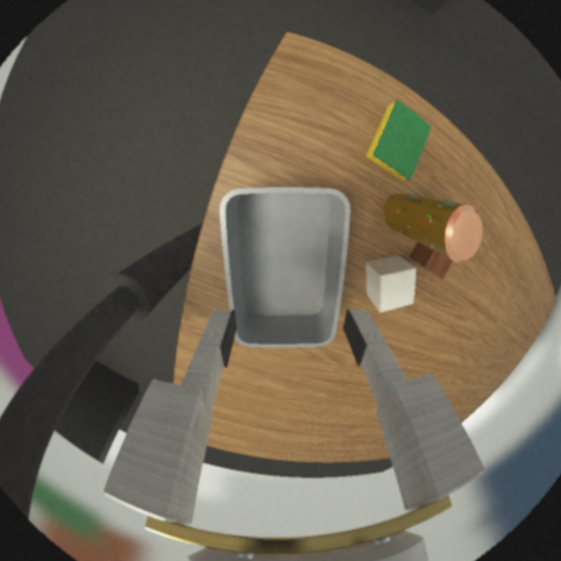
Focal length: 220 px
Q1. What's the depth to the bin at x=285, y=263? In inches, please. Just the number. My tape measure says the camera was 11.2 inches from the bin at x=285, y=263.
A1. 11.2

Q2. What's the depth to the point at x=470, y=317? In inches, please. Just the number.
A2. 13.3

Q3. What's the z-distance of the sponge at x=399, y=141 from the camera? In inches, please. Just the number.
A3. 7.6

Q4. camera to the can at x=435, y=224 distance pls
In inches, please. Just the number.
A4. 5.9

